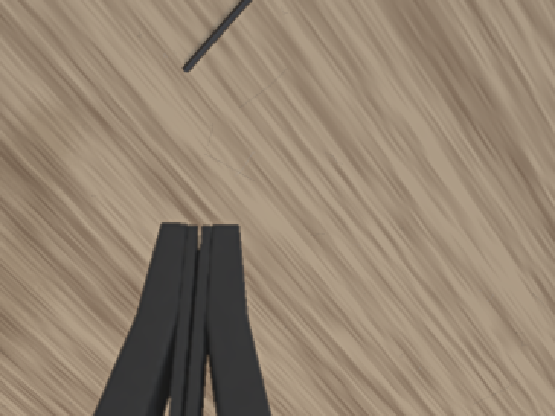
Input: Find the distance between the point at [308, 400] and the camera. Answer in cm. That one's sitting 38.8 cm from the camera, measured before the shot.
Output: 38.8 cm
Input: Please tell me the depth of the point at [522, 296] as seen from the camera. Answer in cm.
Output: 34.9 cm
